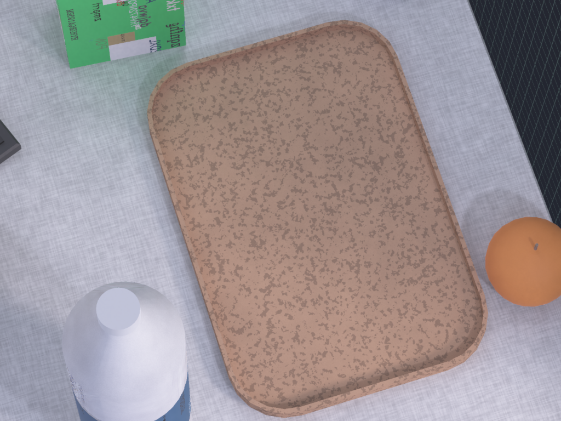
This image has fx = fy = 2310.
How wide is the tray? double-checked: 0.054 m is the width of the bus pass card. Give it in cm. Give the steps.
Distance from the camera ≈ 191.0 cm
Edges: (190, 257), (441, 176)
Size in pixels = √((441 - 190)² + (257 - 176)²) = 264 px
Real size = distance from the camera × size in pixels / focal length = 191.0 × 264 / 2310 = 21.8 cm
